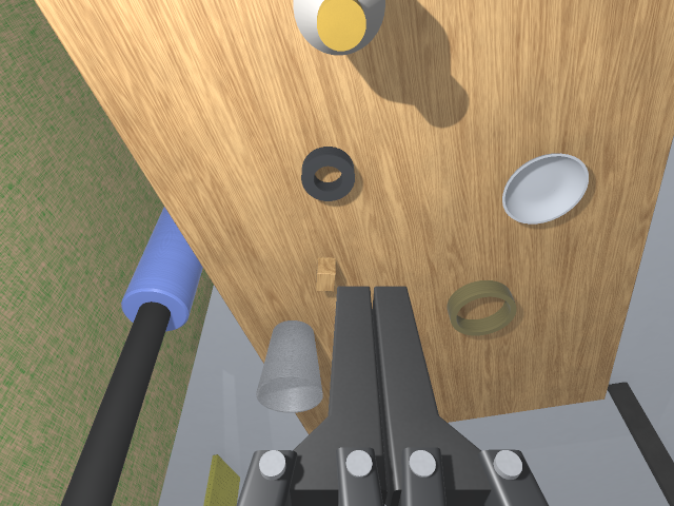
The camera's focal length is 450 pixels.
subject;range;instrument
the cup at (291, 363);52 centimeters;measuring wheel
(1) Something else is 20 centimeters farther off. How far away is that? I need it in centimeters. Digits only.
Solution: 72
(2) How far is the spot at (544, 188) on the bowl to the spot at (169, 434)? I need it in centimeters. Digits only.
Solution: 80.4
